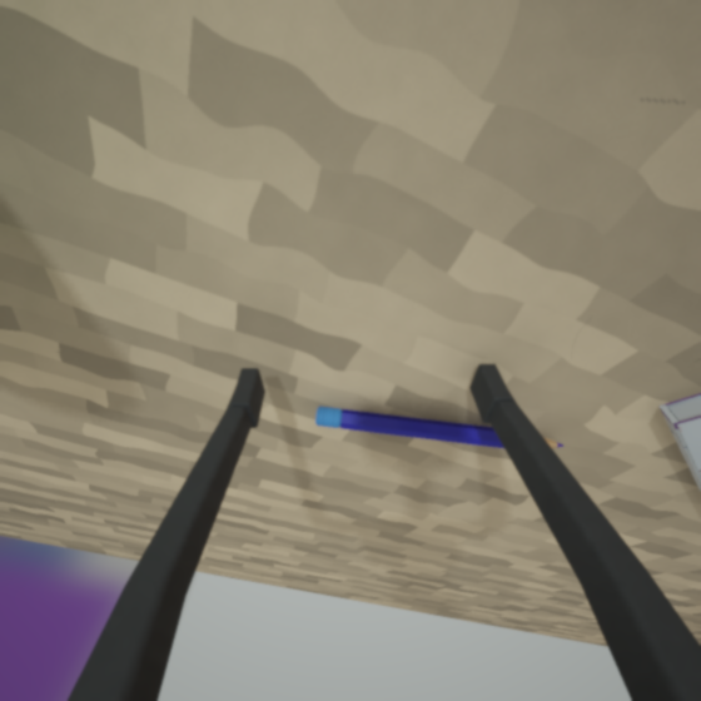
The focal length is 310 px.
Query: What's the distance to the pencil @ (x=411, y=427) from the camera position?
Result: Estimated at 15.4cm.
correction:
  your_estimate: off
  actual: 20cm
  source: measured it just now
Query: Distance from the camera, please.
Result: 20cm from the camera.
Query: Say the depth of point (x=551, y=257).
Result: That's 12.9cm.
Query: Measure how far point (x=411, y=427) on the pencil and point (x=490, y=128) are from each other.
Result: 15.6cm
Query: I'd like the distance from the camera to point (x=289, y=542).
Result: Depth: 41.2cm.
